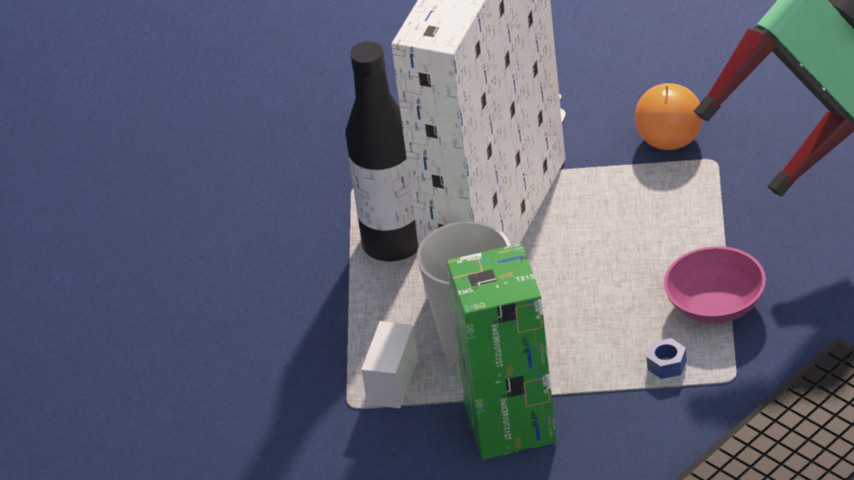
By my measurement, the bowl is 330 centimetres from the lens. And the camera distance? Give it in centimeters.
330
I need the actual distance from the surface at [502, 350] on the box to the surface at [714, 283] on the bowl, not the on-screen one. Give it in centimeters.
29
